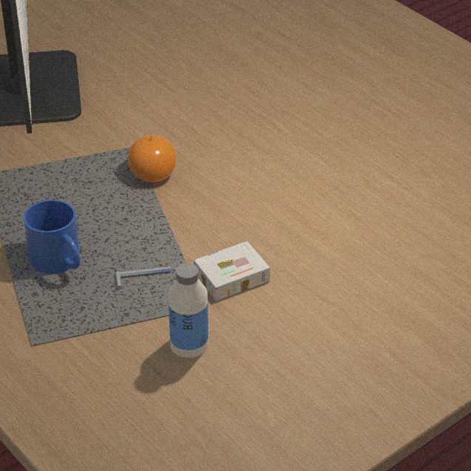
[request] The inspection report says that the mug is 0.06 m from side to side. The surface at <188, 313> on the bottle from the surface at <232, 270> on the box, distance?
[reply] 0.14 m.
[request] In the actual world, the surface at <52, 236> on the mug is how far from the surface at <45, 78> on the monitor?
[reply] 0.42 m.
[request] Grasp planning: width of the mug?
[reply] 0.06 m.
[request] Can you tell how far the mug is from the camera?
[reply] 1.48 m.
